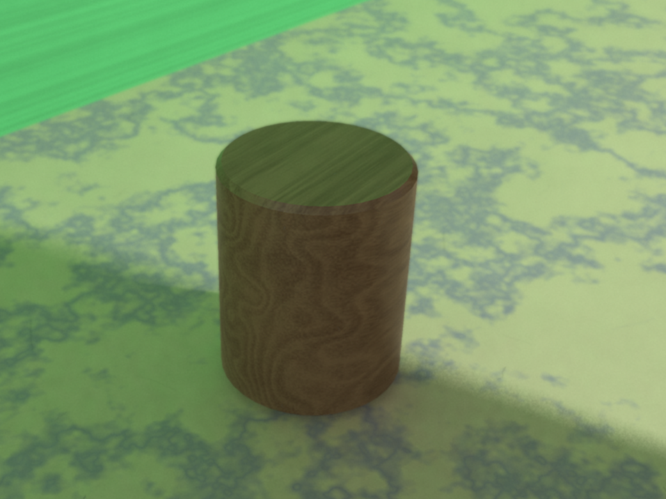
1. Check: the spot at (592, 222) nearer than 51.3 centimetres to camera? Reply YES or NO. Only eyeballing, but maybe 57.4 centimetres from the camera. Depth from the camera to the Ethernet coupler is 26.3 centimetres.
YES.
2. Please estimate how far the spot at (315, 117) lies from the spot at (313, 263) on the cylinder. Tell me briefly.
18.9 centimetres or so.
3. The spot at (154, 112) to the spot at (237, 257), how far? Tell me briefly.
It comes to 18.8 centimetres.
